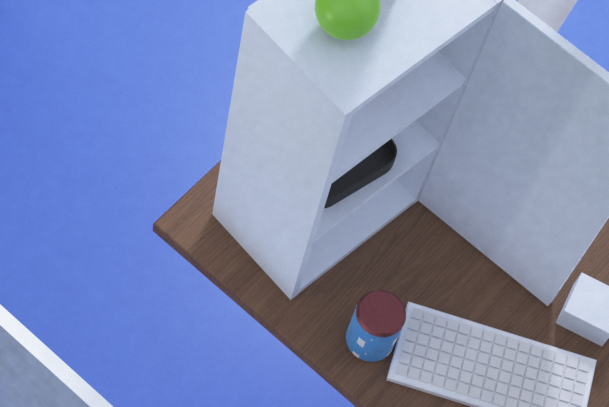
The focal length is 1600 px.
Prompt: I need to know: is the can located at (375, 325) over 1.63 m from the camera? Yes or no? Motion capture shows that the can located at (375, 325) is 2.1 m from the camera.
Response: Yes.

